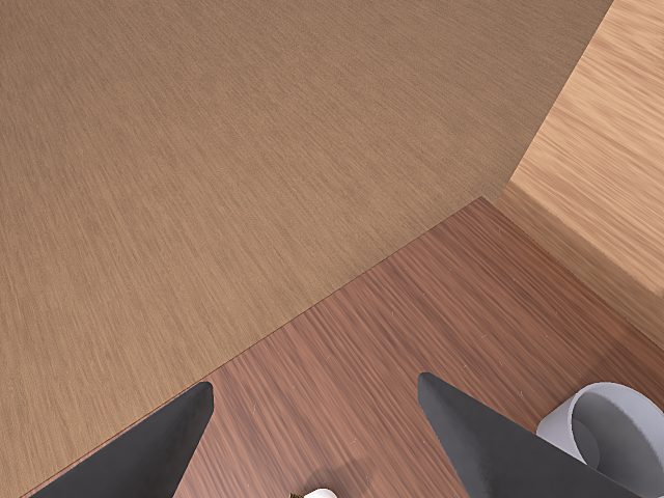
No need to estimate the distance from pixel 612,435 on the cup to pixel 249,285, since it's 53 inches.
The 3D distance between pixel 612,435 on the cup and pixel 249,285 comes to 53 inches.
